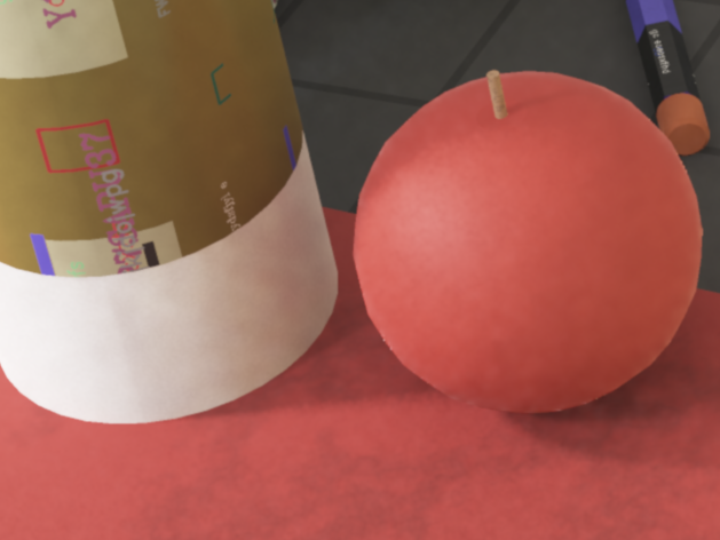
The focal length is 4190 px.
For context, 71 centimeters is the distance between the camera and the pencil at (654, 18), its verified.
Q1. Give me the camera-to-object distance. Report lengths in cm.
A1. 71 centimeters

